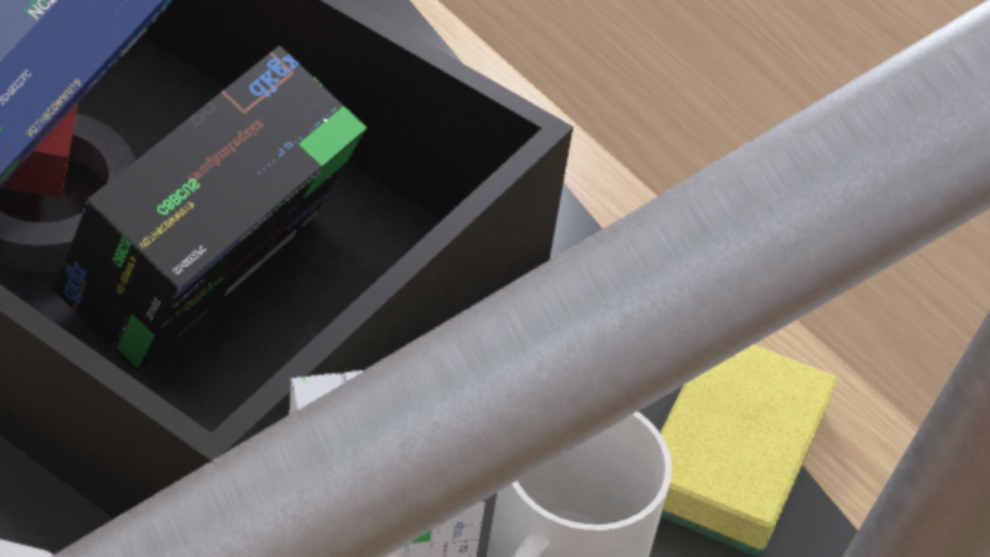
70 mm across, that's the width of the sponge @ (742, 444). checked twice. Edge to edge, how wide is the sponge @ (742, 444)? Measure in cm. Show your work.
Real size = 7.0 cm (as stated)
So the width is 7.0 cm.
